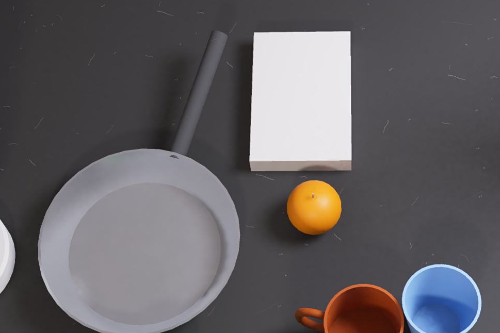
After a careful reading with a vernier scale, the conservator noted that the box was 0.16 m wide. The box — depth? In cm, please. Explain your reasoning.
True size: about 16.0 cm (given)
Opposite edges: (251, 101), (350, 100)
Size in pixels = sqrt((350 - 251)^2 + (101 - 100)^2) = 99 px
Focal length: about 1150 px
Depth = focal length * true size / size in pixels = 1150 * 16.0 / 99 = 185.9 cm
